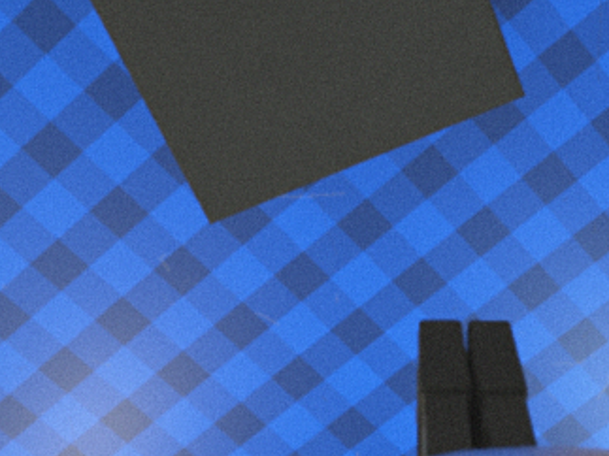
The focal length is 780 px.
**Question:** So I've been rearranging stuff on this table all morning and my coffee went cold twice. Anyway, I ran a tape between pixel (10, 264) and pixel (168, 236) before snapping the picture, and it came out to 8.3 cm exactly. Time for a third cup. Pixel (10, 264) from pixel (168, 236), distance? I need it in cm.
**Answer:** 8.3 cm

